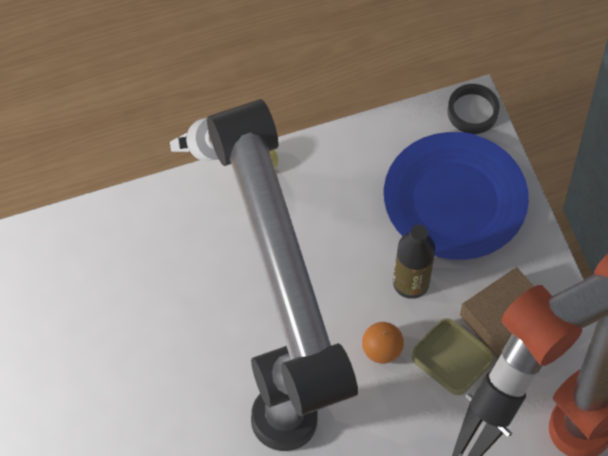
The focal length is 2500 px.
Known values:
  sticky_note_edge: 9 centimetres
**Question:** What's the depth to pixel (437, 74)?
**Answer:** 546 centimetres

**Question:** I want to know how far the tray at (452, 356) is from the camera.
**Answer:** 437 centimetres

